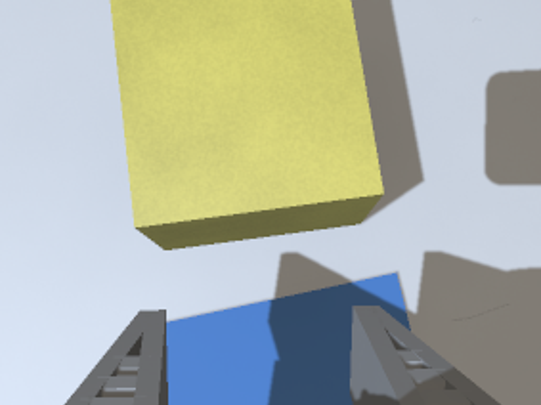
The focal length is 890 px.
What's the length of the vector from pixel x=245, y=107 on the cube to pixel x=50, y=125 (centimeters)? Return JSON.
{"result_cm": 7.2}
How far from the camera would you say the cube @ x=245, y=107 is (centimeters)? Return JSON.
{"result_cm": 17.7}
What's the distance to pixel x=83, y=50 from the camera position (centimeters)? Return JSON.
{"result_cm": 23}
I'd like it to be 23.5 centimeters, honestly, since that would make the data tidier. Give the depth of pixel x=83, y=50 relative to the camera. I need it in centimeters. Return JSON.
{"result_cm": 23}
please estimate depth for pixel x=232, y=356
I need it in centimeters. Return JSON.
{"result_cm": 21.6}
